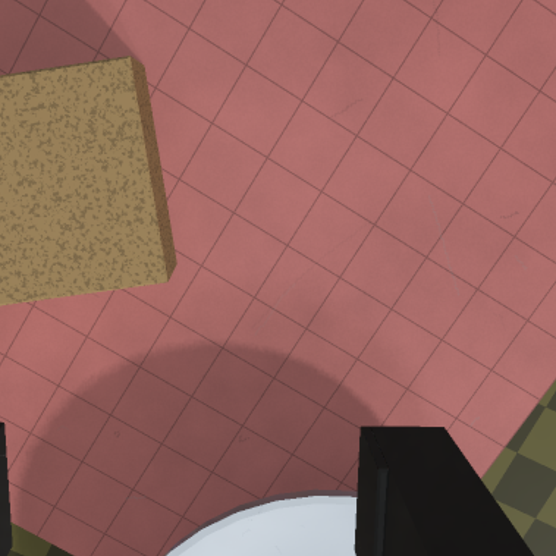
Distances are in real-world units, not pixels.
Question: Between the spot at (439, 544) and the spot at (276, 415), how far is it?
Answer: 7.9 inches

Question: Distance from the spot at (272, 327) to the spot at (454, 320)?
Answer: 2.8 inches

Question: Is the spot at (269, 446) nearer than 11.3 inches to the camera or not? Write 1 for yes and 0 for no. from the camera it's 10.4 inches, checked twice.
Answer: 1

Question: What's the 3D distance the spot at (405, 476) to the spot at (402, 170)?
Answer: 6.5 inches

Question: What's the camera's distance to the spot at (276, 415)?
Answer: 10.3 inches

